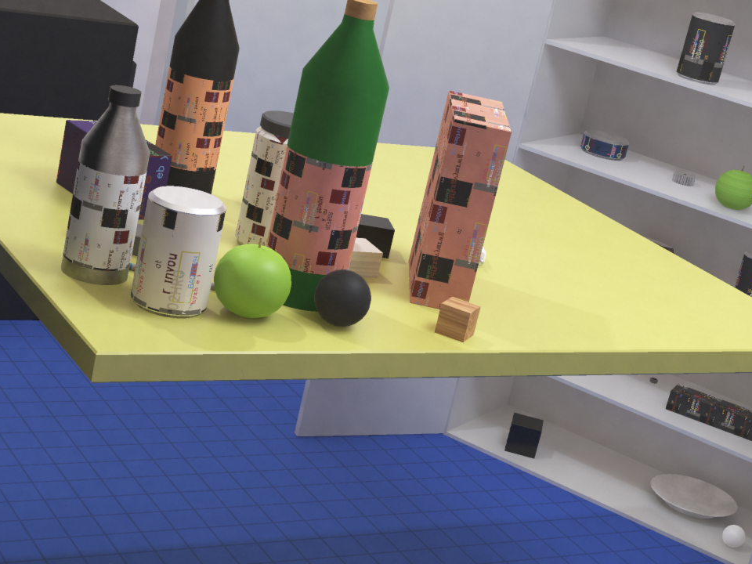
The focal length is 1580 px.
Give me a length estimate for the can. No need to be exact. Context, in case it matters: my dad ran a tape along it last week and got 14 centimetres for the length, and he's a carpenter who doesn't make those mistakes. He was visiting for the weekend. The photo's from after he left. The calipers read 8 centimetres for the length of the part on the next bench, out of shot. 14 centimetres
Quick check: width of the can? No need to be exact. 8 centimetres
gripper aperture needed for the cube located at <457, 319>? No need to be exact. 4 centimetres
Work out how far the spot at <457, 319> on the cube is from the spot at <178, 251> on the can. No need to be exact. 35 centimetres
